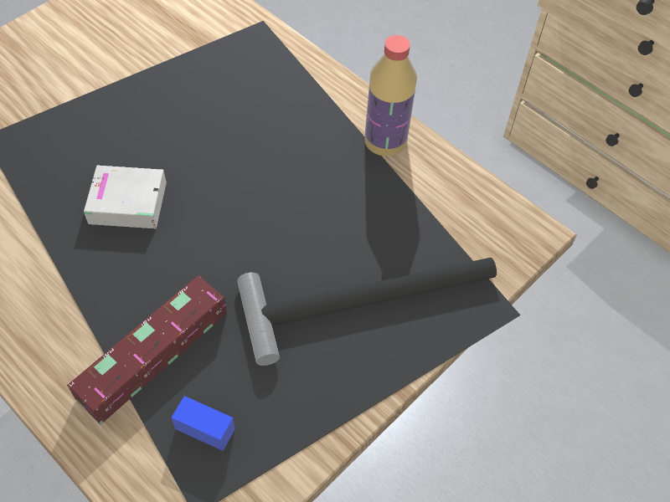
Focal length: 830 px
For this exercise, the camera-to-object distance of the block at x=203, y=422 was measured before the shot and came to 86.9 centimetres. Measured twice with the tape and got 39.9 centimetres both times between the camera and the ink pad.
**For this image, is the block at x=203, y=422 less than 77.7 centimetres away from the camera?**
no

